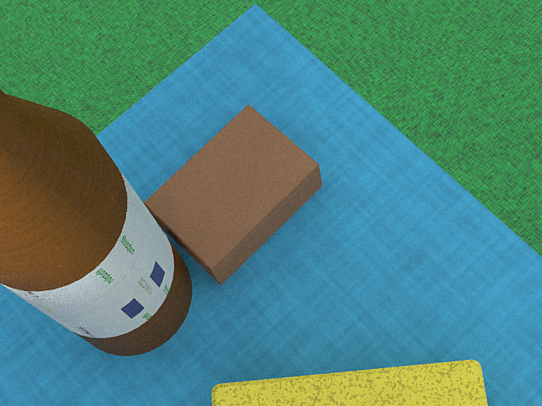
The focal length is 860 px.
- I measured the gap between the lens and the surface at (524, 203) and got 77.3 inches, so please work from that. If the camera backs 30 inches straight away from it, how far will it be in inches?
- That comes to 107.3 inches.
